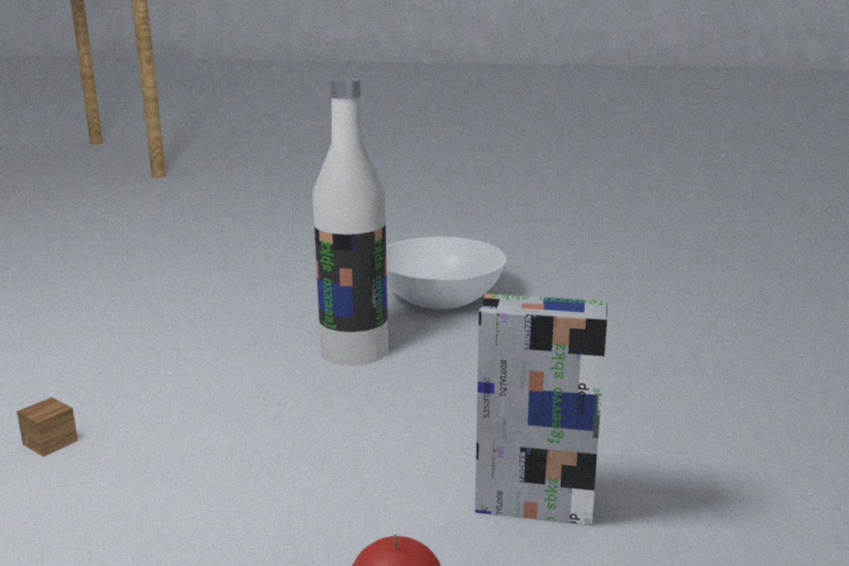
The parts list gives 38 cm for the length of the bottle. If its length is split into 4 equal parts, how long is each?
9.5 cm
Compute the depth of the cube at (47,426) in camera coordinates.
100.7 cm
